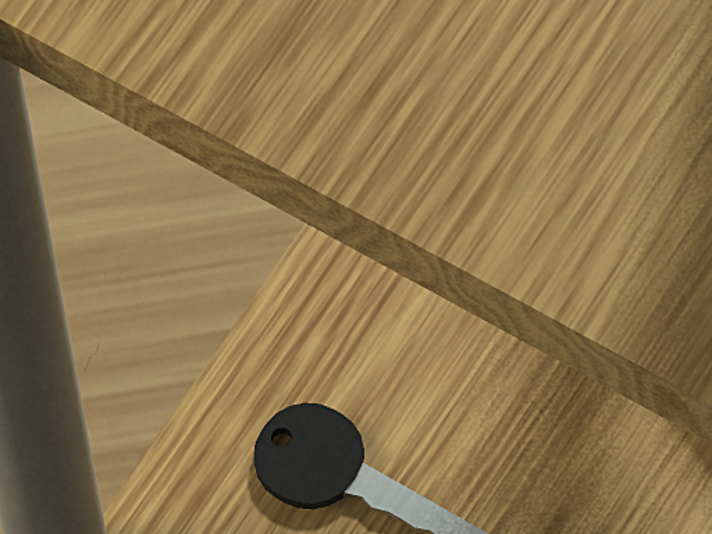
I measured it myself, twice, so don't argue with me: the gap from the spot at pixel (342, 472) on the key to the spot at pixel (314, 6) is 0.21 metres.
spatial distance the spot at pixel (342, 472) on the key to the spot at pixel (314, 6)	0.21 metres
